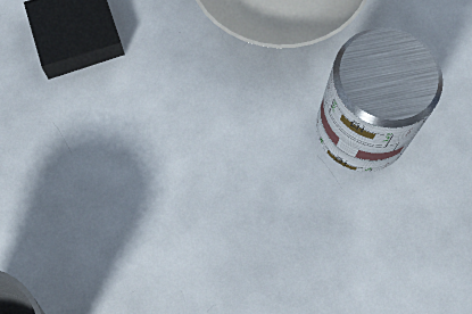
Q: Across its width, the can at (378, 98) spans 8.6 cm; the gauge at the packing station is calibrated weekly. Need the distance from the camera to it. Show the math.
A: Real span = 8.6 cm (given)
Endpoints: (328, 83), (427, 117)
Apparent span = sqrt((427 - 328)^2 + (117 - 83)^2) = 105 px
Focal length: about 720 px
Depth = focal length * real span / apparent span = 720 * 8.6 / 105 = 59.0 cm
